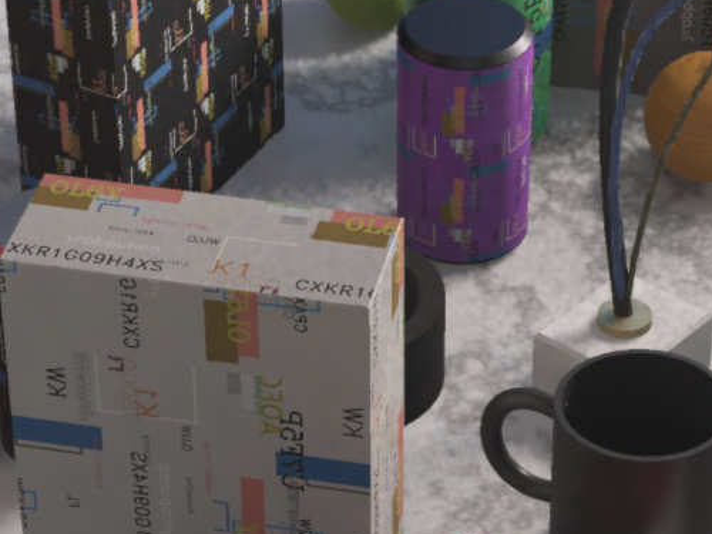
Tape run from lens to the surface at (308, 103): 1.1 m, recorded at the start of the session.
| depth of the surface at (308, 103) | 1.1 m |
